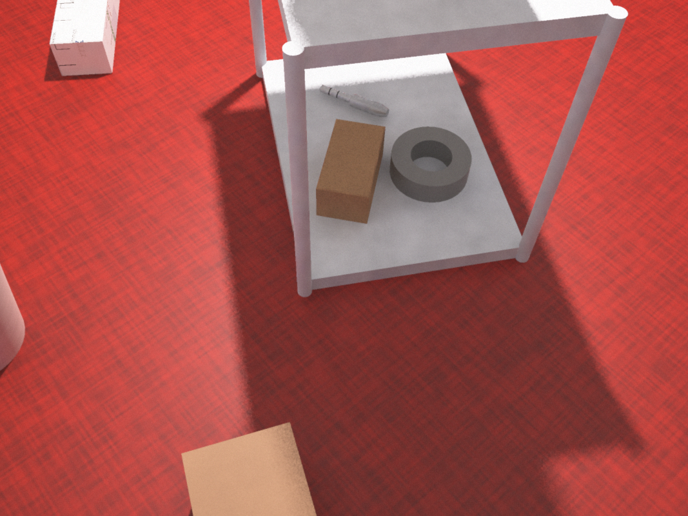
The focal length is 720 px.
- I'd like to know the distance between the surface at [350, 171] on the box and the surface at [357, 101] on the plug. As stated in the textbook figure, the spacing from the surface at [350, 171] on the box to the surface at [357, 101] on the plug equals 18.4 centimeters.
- 18.4 centimeters
